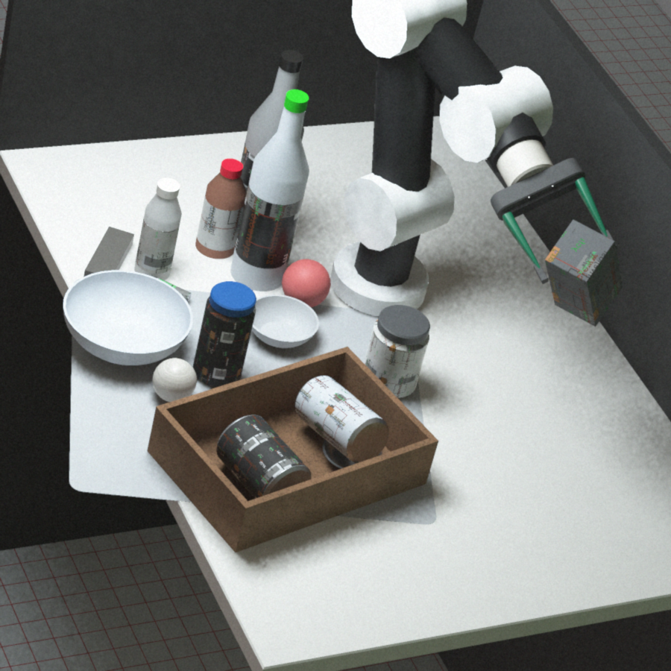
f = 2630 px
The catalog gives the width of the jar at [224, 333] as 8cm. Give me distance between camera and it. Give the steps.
Physical span: about 8.0 cm (given)
Edges: (200, 329), (249, 339)
Span in the image = sqrt((249 - 200)^2 + (339 - 329)^2) = 50 px
Depth = focal length * physical span / span in the image = 2630 * 8.0 / 50 = 420.8 cm
